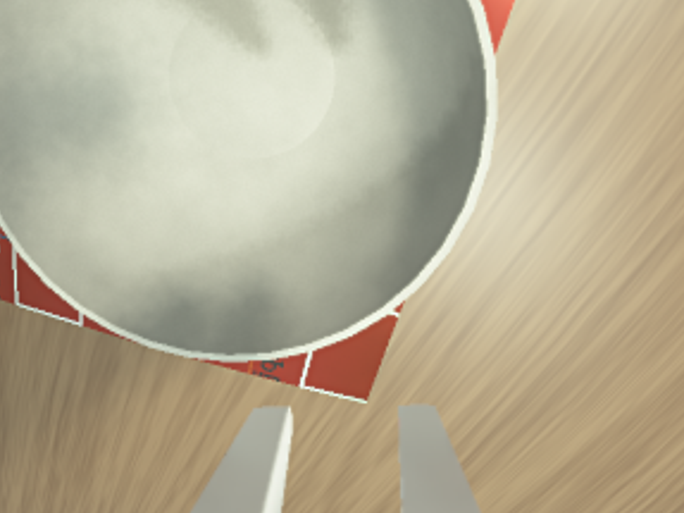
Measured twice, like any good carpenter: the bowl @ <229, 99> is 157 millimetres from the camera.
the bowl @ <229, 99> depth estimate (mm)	157
